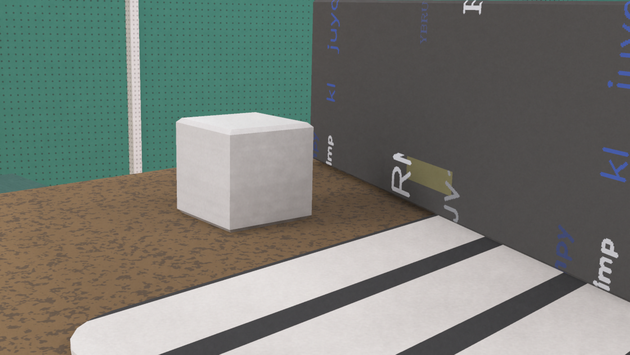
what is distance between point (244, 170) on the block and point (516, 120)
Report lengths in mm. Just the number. 72
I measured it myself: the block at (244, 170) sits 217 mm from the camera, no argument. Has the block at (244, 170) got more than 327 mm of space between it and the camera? no
